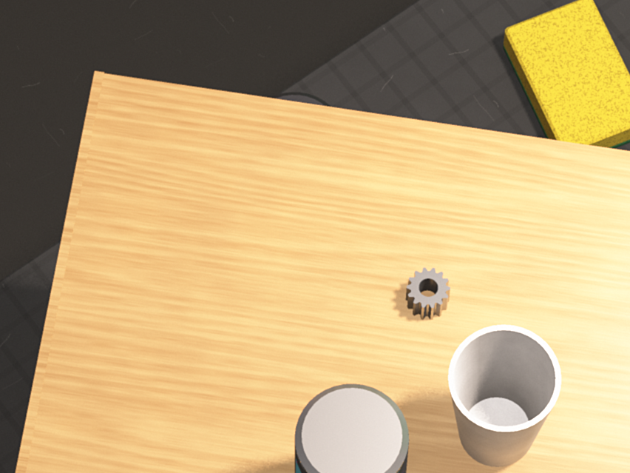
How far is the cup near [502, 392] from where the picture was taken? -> roughly 2.27 metres
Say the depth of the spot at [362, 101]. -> roughly 2.81 metres
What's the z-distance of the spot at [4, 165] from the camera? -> roughly 3.58 metres
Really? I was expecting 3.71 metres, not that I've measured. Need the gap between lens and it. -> roughly 3.58 metres
